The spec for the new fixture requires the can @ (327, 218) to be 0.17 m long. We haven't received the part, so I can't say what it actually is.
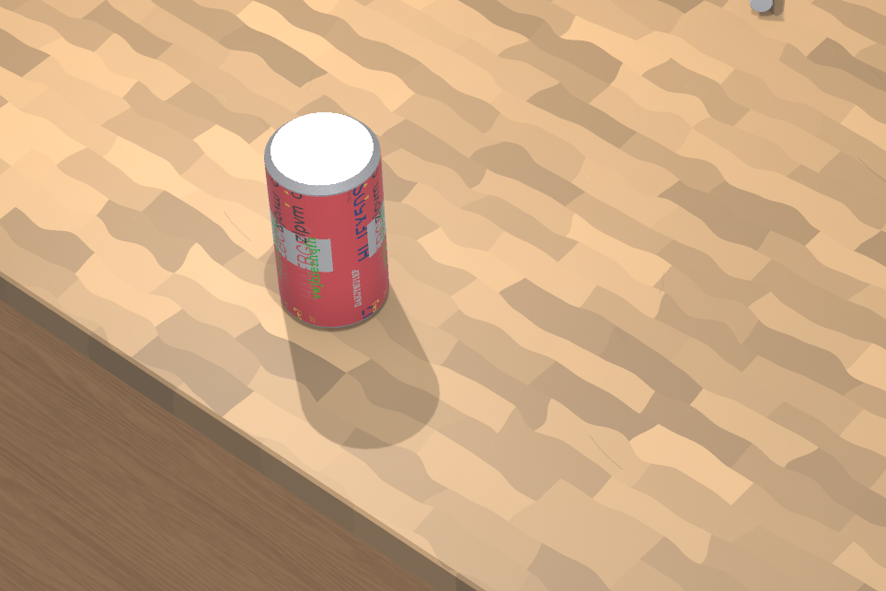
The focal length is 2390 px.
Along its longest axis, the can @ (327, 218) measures 0.13 m.
